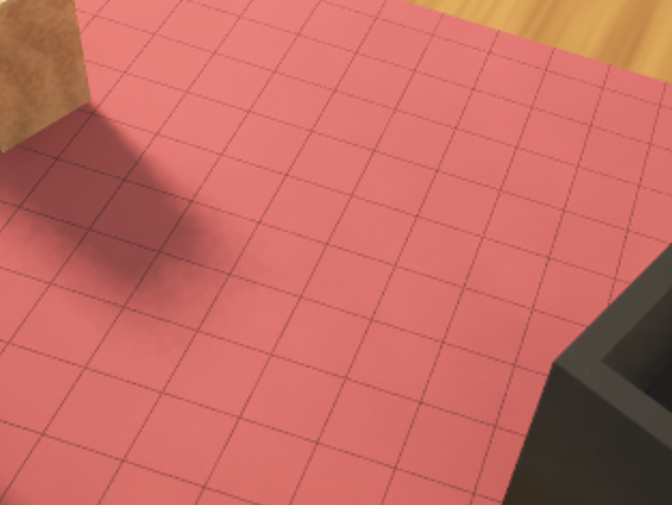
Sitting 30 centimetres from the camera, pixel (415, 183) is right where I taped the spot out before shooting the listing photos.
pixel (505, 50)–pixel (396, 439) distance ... 14.6 centimetres
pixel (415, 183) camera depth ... 30 centimetres
